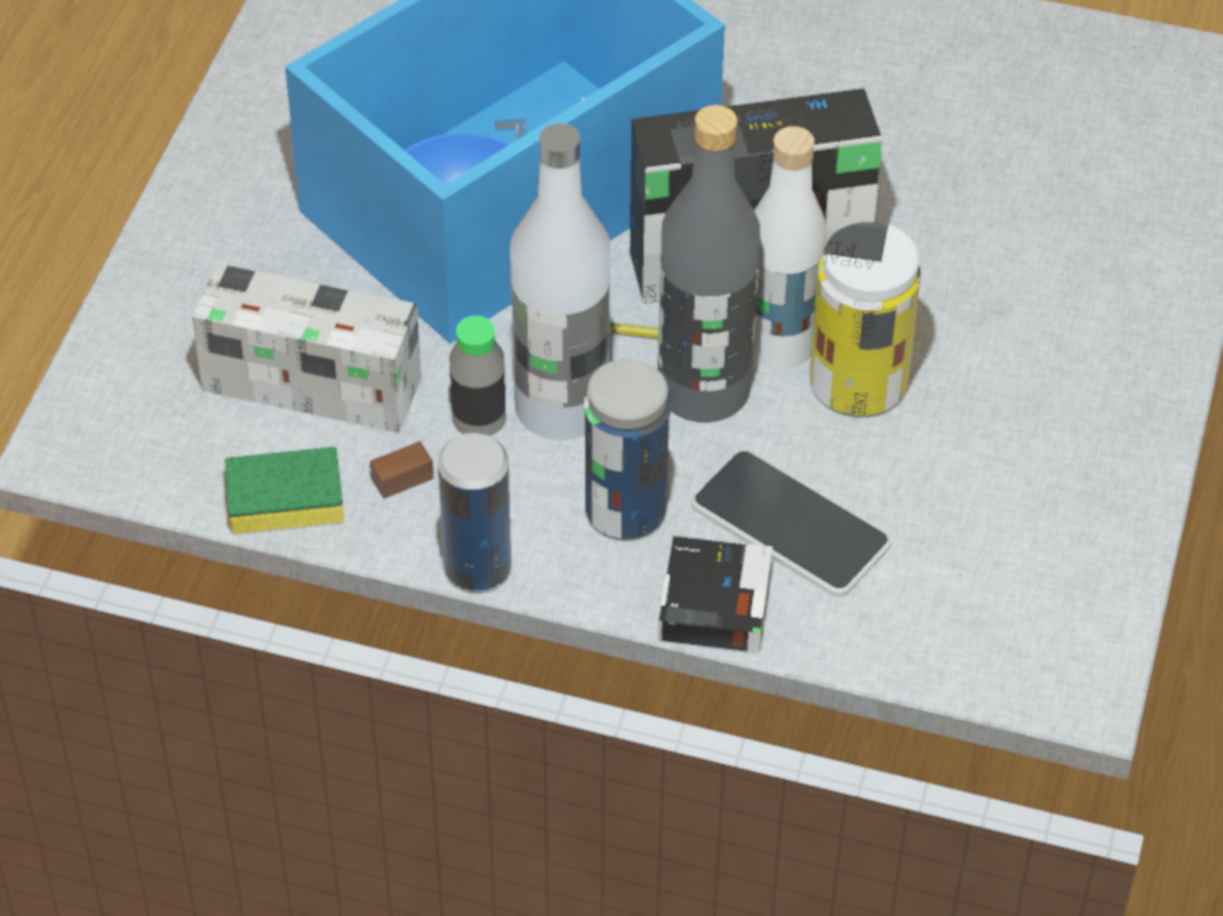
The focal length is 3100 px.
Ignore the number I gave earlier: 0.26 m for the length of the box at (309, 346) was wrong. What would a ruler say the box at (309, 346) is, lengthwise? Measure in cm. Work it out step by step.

Distance ≈ 245.7 cm
Edge pixels: (193, 324), (420, 371)
Span in pixels = √((420 - 193)² + (371 - 324)²) = 232 px
Real span = distance · span in pixels / focal length = 245.7 · 232 / 3100 = 18.4 cm
